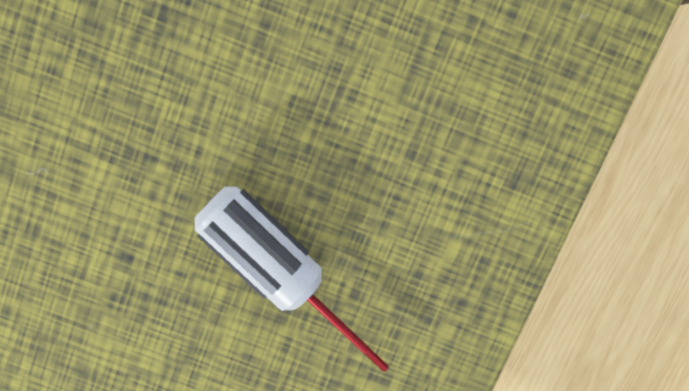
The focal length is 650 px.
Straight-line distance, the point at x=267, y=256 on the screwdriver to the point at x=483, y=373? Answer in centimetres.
roughly 9.6cm

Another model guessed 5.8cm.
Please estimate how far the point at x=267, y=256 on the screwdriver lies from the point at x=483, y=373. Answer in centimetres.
Just about 9.6cm.

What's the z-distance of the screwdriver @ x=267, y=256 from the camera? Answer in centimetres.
It's about 21.3cm away.

